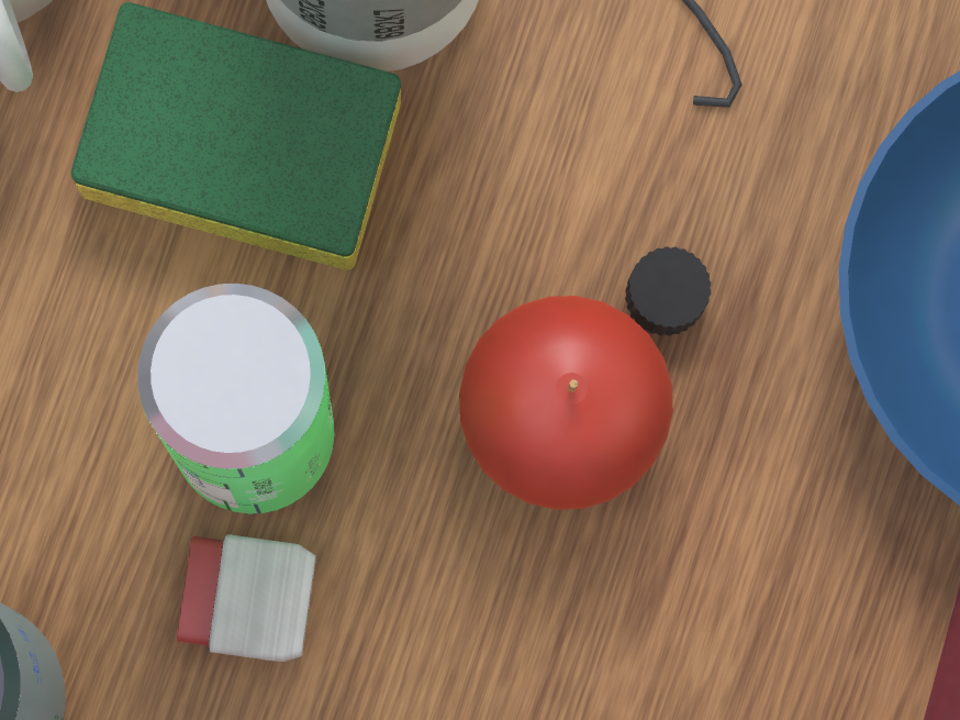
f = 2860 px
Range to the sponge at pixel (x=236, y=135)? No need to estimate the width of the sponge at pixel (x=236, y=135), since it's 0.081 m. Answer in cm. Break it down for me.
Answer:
True span = 8.1 cm (as stated)
Edge pixels: (210, 231), (262, 38)
Span in pixels = sqrt((262 - 210)^2 + (231 - 38)^2) = 200 px
Distance from the camera = focal length * true span / span in pixels = 2860 * 8.1 / 200 = 115.8 cm
